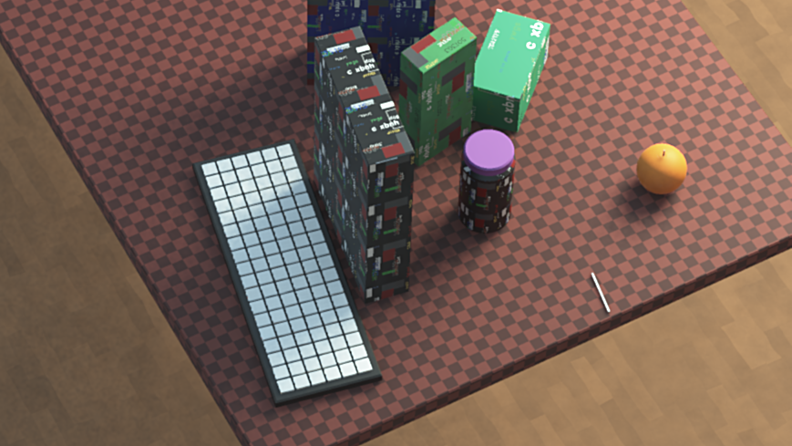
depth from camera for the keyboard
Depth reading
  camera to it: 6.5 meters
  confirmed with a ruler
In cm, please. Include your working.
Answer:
Distance from the camera = 650.0 cm, as given
Answer: 650.0 cm
